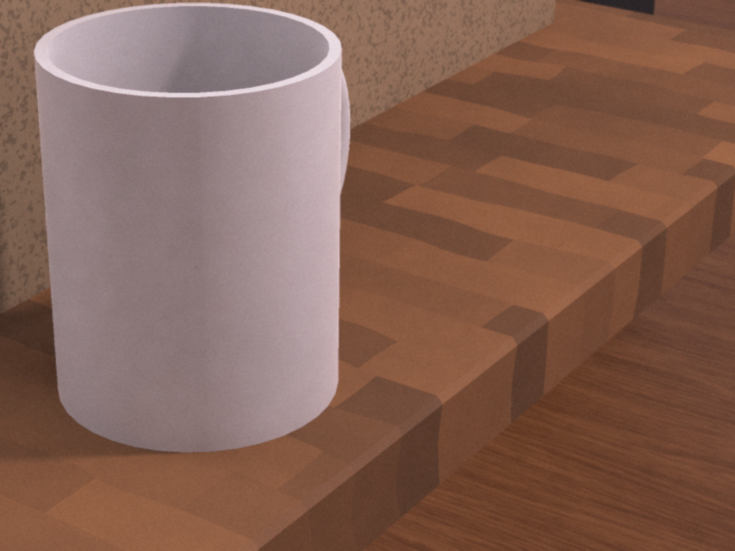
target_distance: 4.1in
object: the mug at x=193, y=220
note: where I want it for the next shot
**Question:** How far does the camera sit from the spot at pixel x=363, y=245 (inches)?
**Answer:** 21.6in

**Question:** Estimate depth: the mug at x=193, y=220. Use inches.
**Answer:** 15.9in

